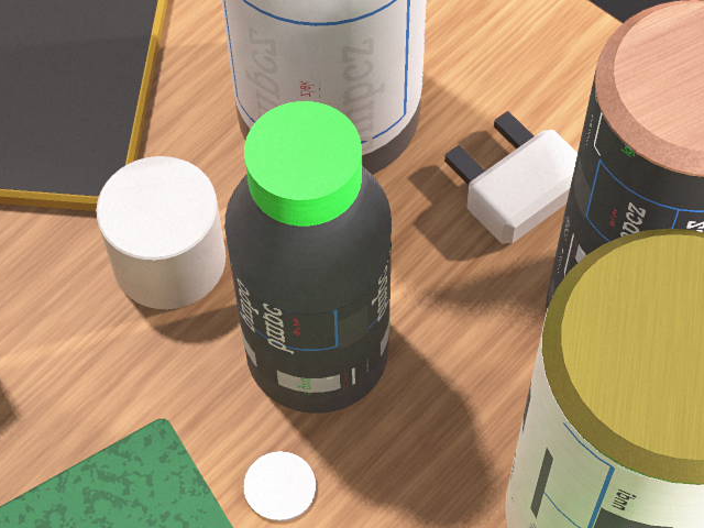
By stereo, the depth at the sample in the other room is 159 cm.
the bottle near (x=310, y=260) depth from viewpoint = 40 cm.
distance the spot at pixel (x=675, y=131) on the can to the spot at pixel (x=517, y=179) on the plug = 14 cm.
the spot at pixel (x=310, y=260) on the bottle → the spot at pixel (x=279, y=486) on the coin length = 10 cm.
